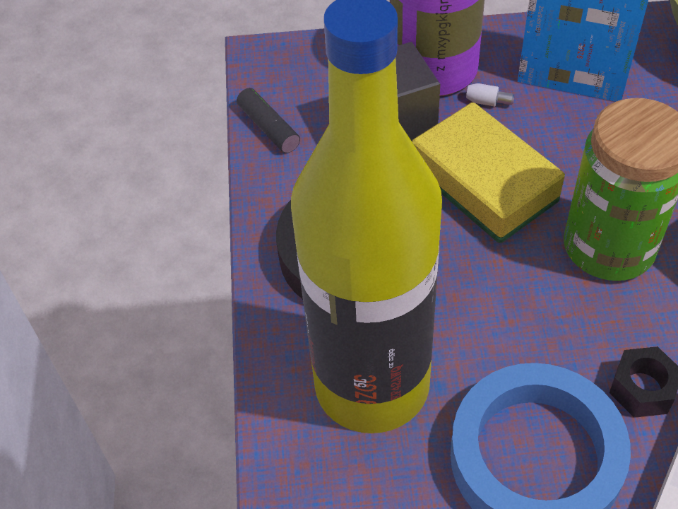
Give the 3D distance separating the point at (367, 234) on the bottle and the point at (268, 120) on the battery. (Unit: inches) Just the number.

12.7

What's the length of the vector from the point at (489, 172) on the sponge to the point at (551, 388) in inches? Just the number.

6.9

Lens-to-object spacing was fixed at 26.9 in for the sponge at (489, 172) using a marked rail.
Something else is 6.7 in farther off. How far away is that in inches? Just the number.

33.6

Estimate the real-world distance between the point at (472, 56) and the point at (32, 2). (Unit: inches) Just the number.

68.3

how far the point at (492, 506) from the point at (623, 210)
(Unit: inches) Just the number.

7.9

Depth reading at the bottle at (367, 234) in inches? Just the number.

17.5

